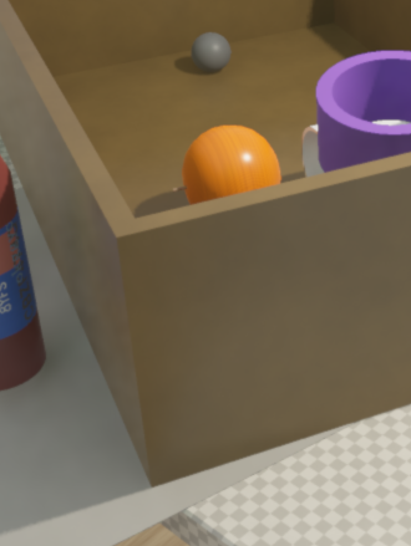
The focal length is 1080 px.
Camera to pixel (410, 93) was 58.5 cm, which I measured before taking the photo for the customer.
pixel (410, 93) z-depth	58.5 cm
